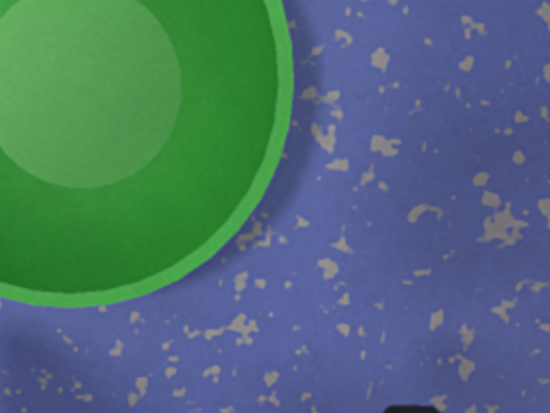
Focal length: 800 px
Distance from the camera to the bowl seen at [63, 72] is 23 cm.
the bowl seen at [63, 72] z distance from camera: 23 cm
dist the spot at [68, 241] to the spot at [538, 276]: 15 cm
